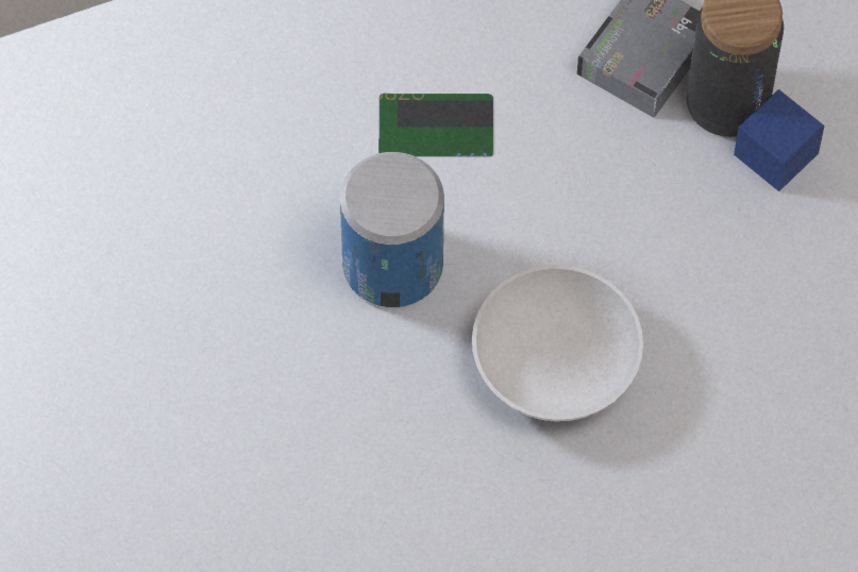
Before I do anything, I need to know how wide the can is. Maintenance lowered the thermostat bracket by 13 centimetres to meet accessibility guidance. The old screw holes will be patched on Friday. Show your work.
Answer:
Distance from the camera: about 246.4 cm
Opposite edges: (341, 230), (442, 230)
Span in the image = 442 - 341 = 101 px
Focal length: about 3470 px
Physical span = distance from the camera * span in the image / focal length = 246.4 * 101 / 3470 = 7.2 cm
